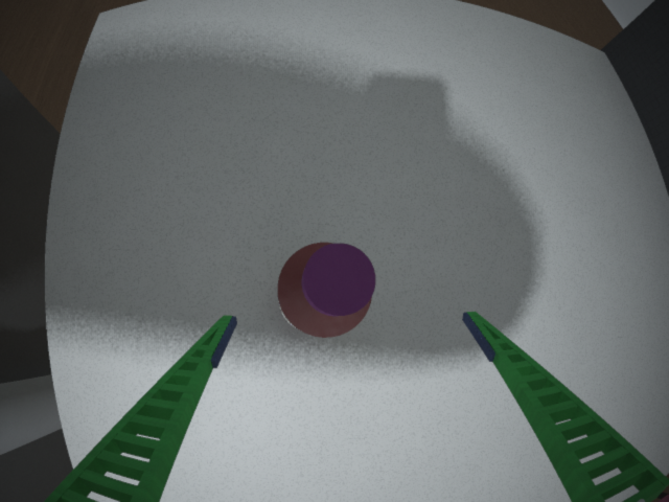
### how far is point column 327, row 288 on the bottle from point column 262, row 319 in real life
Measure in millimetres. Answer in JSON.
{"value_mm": 153}

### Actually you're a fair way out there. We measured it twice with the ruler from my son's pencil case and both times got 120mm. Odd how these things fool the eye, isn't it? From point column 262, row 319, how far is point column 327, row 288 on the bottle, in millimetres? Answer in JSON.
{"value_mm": 120}

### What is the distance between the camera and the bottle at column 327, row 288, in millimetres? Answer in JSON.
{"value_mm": 104}

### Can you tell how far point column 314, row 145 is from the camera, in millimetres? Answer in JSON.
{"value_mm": 242}

